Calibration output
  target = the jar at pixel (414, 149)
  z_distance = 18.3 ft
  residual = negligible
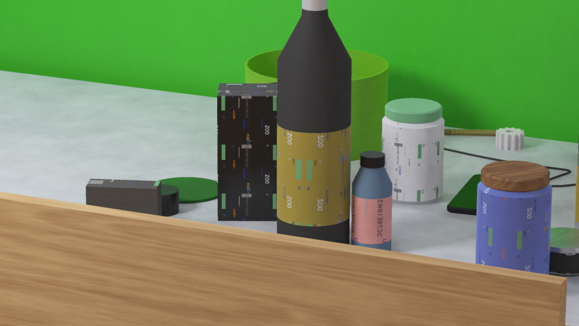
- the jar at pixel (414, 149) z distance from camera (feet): 18.3
